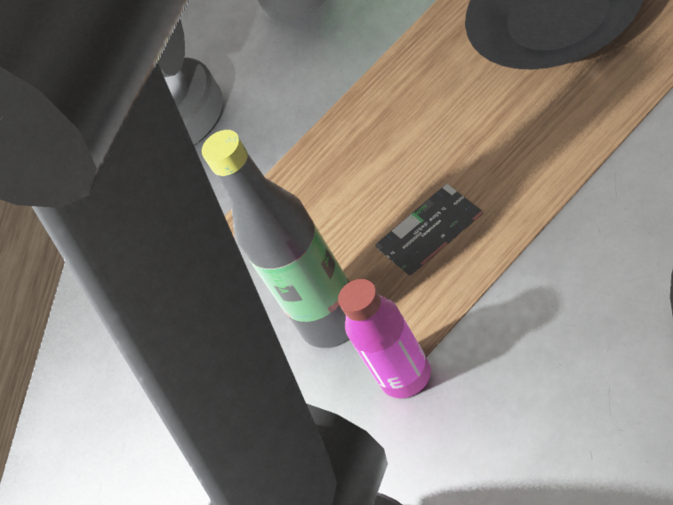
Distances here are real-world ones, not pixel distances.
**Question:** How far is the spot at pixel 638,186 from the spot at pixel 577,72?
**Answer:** 15.2 centimetres.

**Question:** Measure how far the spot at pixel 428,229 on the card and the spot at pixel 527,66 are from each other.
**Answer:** 18.2 centimetres.

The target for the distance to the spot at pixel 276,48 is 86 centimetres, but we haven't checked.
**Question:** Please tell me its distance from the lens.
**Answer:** 151.4 centimetres.

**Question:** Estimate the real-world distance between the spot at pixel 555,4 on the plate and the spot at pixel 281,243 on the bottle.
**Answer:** 41.7 centimetres.

